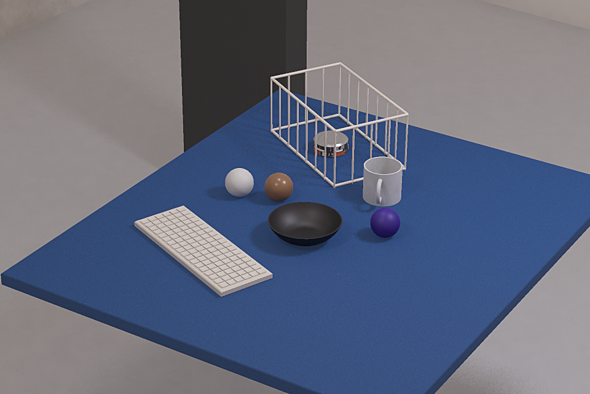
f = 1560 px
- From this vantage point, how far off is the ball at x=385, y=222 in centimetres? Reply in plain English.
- The ball at x=385, y=222 sits 343 centimeters from the camera.
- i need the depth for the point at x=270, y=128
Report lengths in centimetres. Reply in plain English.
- Relative to the camera, the point at x=270, y=128 sits at a depth of 392 centimeters.
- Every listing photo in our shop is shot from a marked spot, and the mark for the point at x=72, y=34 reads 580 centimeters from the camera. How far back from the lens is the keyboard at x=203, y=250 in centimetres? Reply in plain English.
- The range from the camera to the keyboard at x=203, y=250 is 311 centimeters.
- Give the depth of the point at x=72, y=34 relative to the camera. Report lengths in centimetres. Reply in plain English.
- In camera coordinates, the point at x=72, y=34 has a depth of 580 centimeters.
